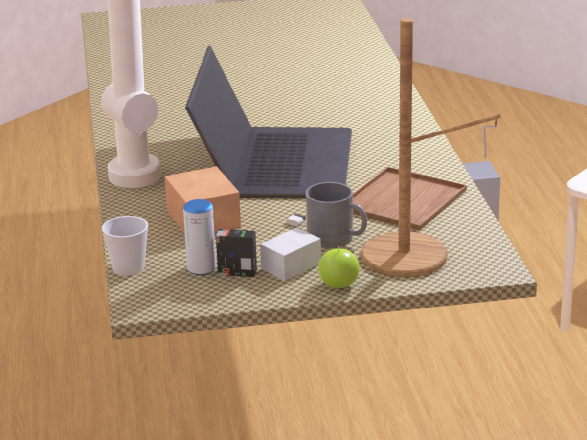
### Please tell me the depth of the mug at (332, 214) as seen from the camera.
2.8m.

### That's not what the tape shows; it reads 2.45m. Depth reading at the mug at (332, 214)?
2.45m.

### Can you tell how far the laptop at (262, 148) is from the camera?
2.82m.

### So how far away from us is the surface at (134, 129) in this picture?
2.65m.

